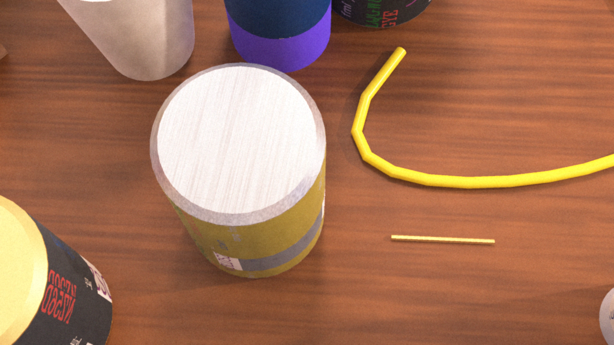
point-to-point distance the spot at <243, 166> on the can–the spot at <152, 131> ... 4.3 centimetres
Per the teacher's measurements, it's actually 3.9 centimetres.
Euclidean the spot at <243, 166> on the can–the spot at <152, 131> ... 3.9 centimetres
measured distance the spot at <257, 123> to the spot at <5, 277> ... 10.5 centimetres
